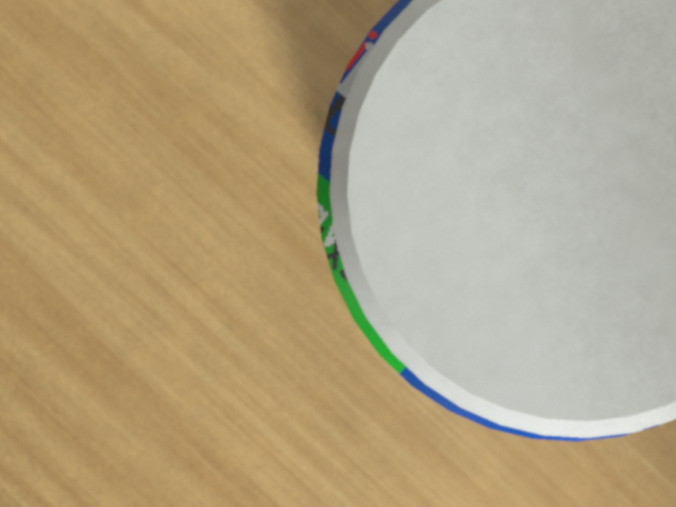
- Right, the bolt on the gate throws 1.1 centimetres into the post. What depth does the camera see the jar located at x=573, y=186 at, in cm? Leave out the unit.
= 24.9
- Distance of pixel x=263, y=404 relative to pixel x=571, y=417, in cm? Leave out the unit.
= 12
